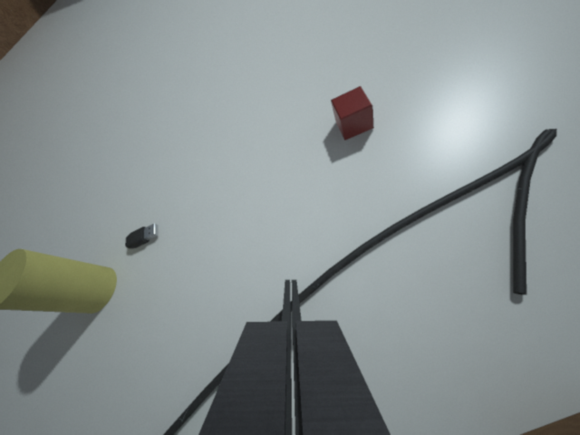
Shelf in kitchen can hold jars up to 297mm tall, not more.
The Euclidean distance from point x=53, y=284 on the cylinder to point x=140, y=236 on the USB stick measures 65mm.
